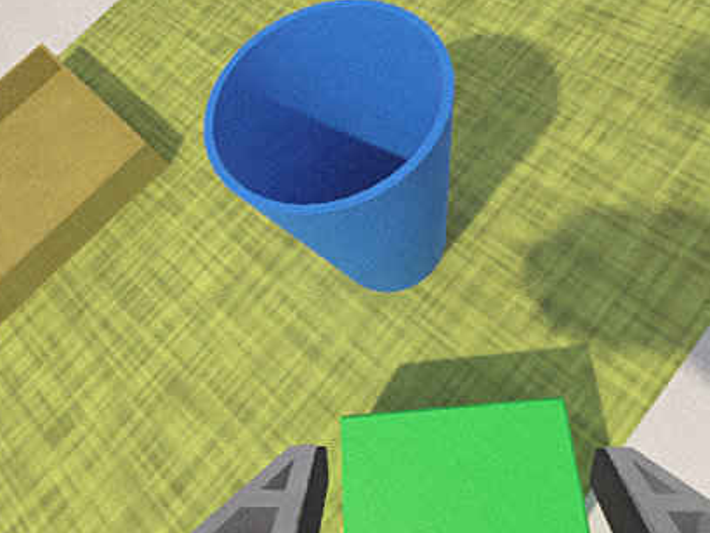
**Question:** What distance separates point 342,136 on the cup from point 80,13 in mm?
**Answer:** 287 millimeters

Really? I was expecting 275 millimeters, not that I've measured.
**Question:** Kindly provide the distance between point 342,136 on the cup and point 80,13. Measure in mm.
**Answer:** 287 millimeters

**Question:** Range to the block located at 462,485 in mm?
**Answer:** 157 millimeters

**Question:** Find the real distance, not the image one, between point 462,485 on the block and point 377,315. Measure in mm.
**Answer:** 89 millimeters

